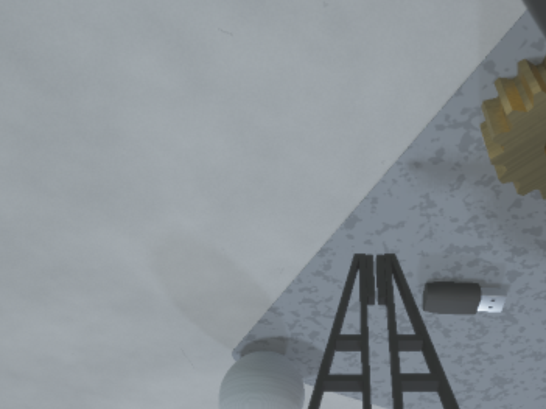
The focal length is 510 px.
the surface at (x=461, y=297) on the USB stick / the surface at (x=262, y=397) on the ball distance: 10.3 cm
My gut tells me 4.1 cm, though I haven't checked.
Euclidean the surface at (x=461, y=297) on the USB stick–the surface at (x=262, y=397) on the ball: 10.3 cm
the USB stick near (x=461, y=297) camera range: 21.5 cm
